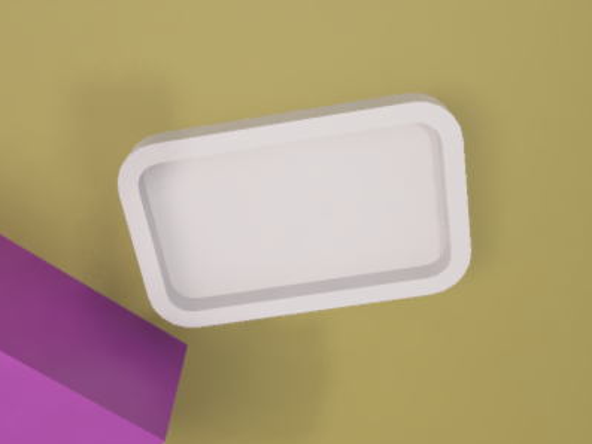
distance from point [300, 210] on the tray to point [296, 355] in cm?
Approximately 6.5 centimetres

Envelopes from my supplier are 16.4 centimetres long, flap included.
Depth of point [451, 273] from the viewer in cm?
Approximately 24.8 centimetres

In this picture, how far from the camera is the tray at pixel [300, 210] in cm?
Approximately 24.8 centimetres

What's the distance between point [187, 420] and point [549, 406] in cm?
Approximately 15.2 centimetres

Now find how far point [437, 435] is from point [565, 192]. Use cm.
Approximately 11.8 centimetres

